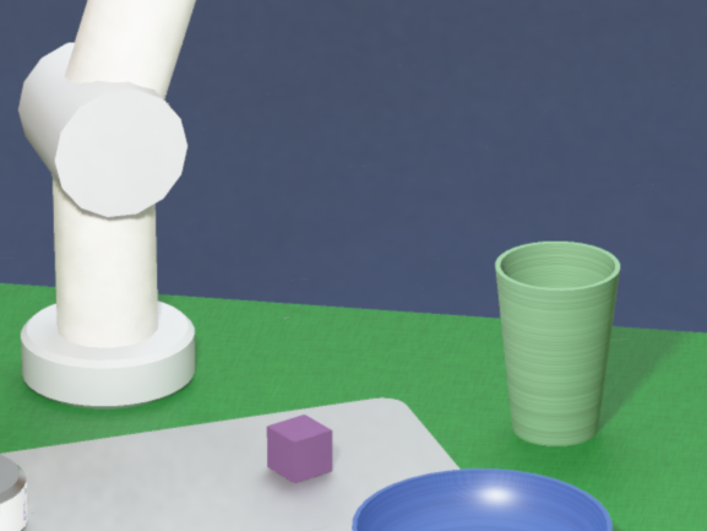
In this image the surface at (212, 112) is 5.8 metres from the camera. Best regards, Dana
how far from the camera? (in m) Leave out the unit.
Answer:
5.8
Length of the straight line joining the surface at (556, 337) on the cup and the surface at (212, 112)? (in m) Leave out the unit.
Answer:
2.84
